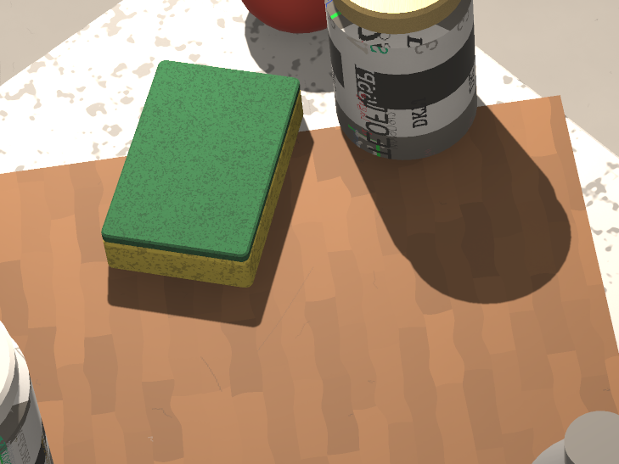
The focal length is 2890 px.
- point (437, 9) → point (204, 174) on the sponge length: 147 millimetres
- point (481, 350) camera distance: 1386 millimetres
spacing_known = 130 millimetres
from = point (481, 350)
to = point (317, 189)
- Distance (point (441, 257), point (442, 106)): 76 millimetres
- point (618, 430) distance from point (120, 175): 356 millimetres
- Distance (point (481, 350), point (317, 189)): 130 millimetres
